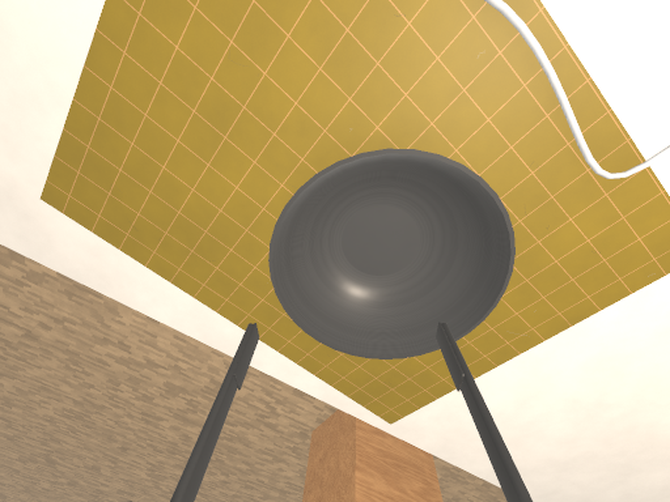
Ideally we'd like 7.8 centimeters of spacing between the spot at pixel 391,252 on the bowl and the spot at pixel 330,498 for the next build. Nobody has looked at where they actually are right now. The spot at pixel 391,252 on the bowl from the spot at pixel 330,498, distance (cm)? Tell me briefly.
138.7 centimeters
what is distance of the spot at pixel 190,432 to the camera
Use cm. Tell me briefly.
Estimated at 170.7 centimeters.
